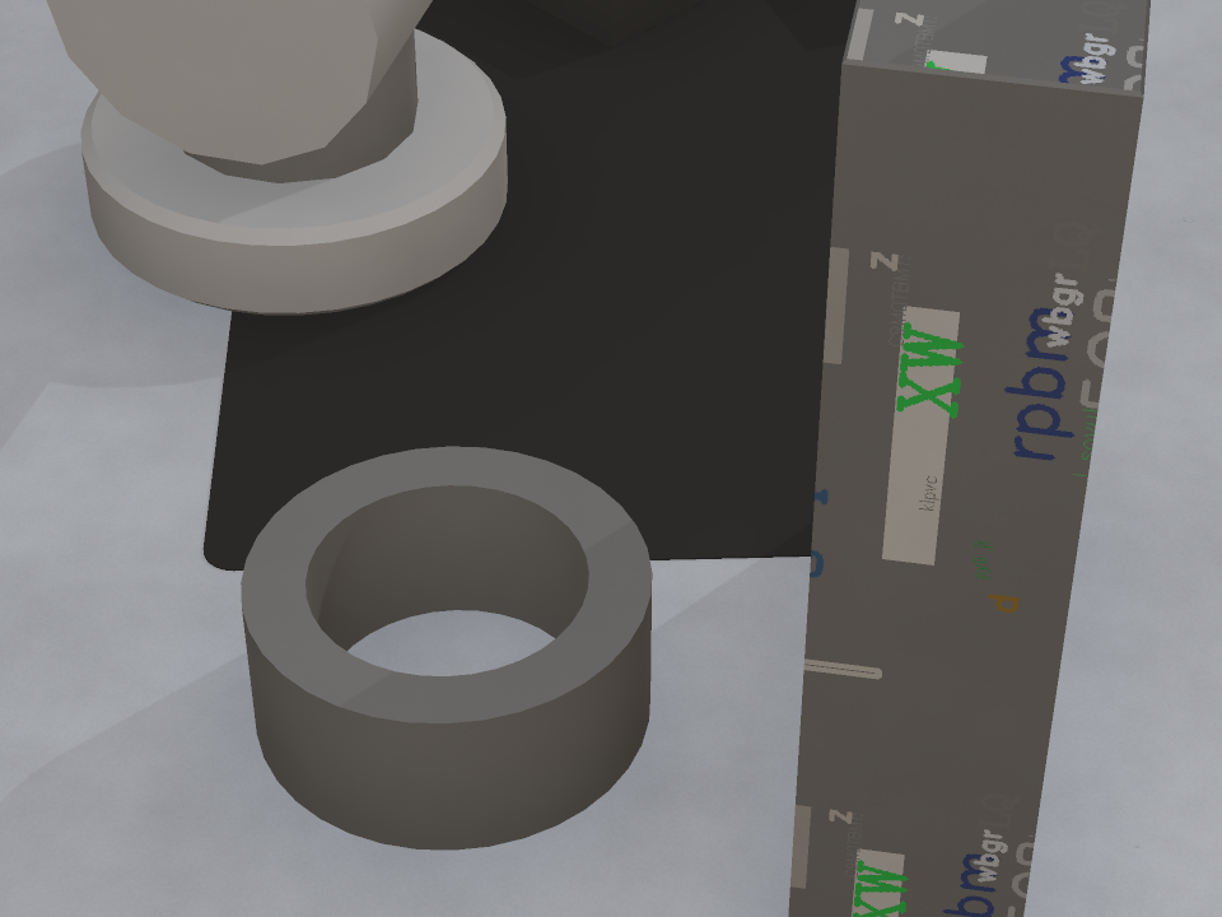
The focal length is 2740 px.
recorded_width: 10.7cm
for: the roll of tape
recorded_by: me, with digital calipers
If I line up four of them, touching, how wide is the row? That comes to 42.8cm.
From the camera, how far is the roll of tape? 70.5cm.
